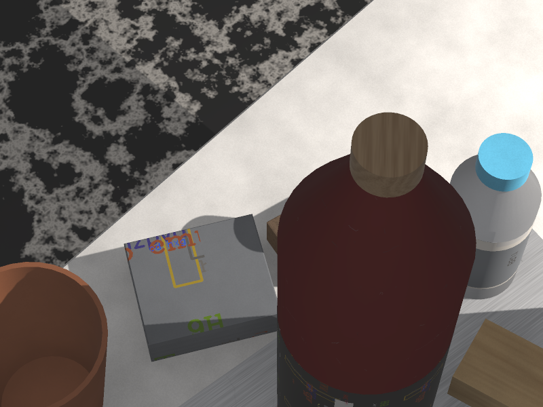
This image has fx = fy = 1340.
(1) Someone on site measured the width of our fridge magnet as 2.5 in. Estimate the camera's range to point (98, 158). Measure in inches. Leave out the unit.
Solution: 67.6
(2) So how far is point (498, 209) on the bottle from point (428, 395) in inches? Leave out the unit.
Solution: 4.9
